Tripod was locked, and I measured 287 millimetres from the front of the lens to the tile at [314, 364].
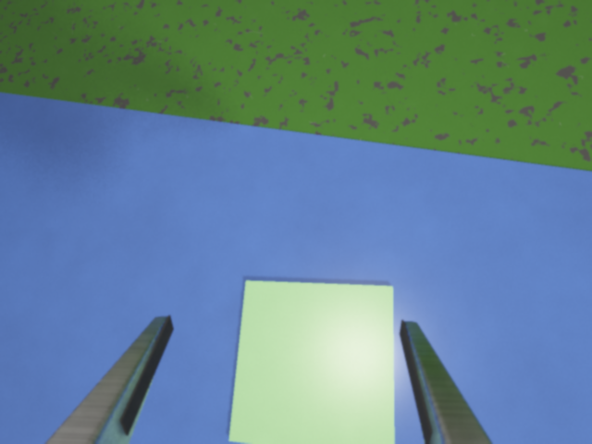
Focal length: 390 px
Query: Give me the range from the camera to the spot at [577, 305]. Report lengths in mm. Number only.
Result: 271
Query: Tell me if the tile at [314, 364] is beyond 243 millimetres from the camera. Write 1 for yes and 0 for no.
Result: 1
